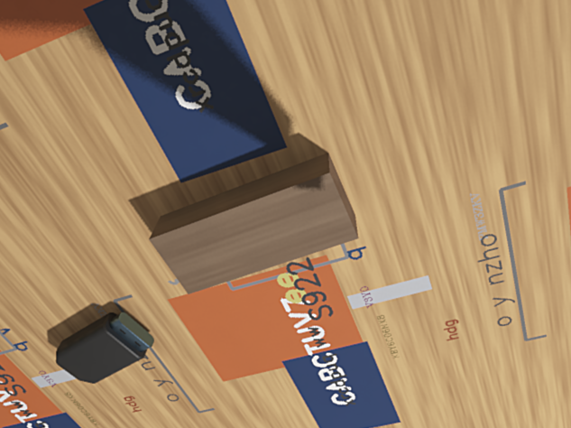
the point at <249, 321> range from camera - 221 mm.
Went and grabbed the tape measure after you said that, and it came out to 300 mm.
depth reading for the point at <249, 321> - 300 mm.
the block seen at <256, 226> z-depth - 236 mm.
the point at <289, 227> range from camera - 235 mm.
